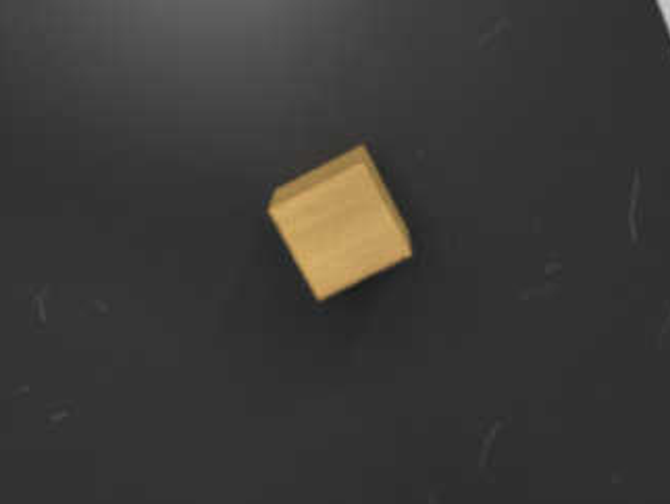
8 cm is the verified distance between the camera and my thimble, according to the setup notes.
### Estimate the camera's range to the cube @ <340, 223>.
21 cm

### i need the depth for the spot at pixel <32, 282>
23 cm

